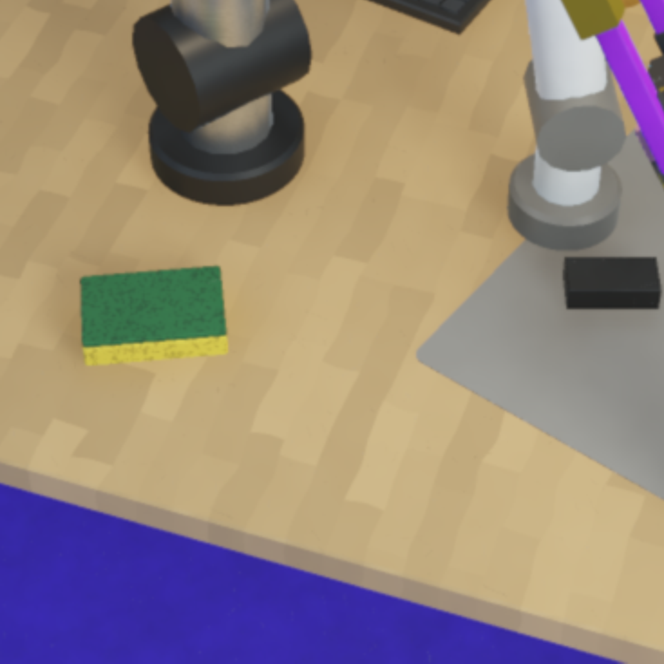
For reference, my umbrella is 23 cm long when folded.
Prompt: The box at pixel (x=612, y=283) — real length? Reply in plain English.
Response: About 7 cm, I think.

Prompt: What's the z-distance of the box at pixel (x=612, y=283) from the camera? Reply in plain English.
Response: Depth: 148 cm.

